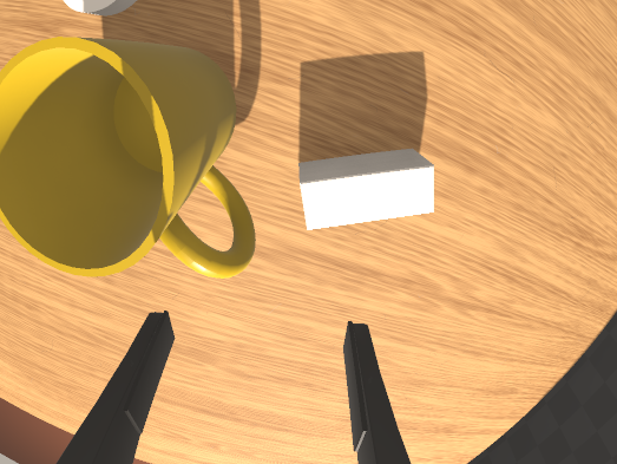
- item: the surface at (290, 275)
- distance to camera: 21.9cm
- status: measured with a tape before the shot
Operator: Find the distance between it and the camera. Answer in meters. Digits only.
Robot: 0.219
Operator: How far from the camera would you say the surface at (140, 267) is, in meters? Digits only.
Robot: 0.213
